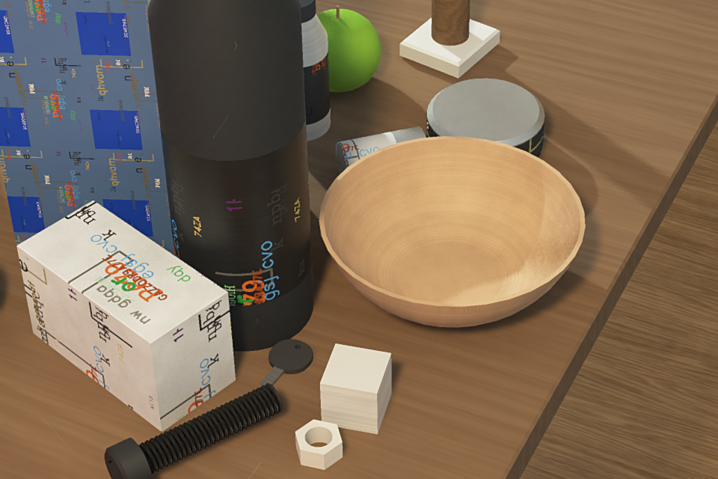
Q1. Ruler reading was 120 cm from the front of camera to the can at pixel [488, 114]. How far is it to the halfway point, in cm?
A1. 60 cm

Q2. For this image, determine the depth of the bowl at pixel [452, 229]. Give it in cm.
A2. approx. 115 cm

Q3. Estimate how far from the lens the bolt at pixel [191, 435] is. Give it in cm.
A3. approx. 99.2 cm

